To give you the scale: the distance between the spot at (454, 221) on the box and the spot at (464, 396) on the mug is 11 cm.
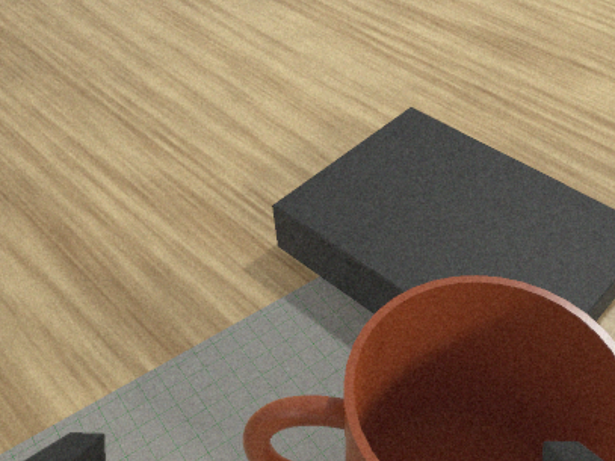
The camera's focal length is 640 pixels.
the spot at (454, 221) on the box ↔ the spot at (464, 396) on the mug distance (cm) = 11
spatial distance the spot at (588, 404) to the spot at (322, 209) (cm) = 20
